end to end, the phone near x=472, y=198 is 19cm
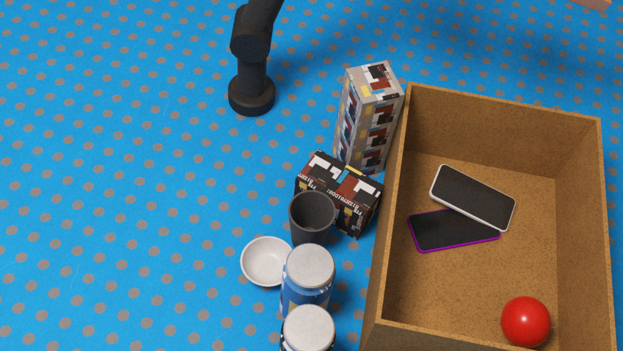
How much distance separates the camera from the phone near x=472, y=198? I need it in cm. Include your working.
True size: about 19.0 cm (from the question)
Endpoints: (434, 179), (511, 217)
Apparent size = sqrt((511 - 434)^2 + (217 - 179)^2) = 86 px
Focal length: about 680 px
Distance from the camera = focal length * true size / apparent size = 680 * 19.0 / 86 = 150.2 cm
